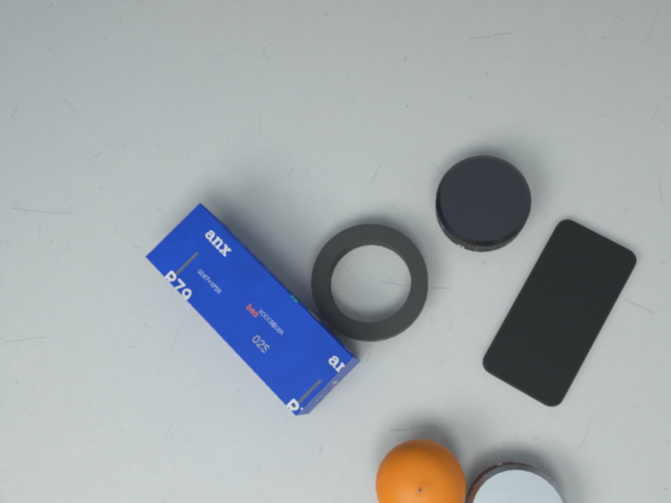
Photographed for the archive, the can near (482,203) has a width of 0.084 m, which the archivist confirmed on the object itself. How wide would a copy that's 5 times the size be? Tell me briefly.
Going by the figure you gave, it's 0.42 m.

